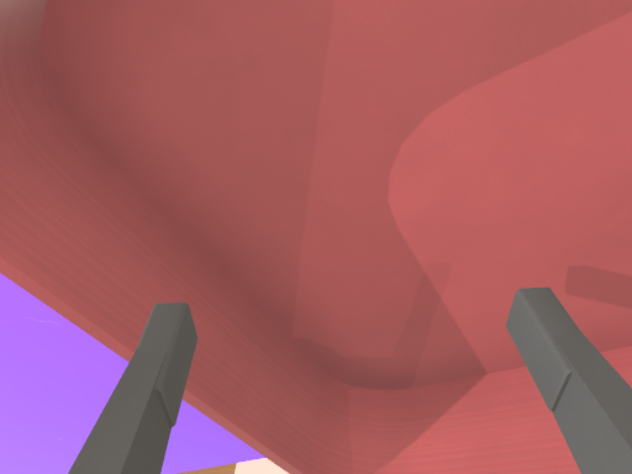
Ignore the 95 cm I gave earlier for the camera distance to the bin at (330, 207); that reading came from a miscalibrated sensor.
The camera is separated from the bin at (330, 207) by 18 cm.
